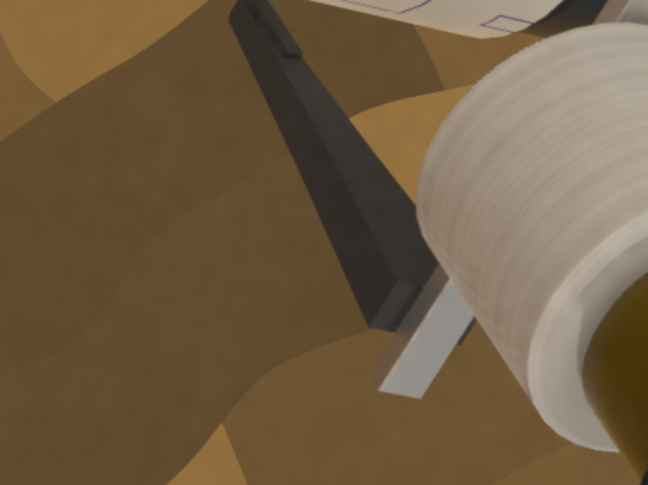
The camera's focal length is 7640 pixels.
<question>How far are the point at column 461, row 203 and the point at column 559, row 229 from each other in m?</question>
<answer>Around 0.03 m</answer>
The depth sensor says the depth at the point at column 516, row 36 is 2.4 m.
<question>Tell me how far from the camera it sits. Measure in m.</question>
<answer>2.4 m</answer>
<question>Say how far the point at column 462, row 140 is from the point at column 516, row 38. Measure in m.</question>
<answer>Around 0.92 m</answer>
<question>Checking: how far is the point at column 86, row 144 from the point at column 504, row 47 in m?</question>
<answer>Around 0.13 m</answer>
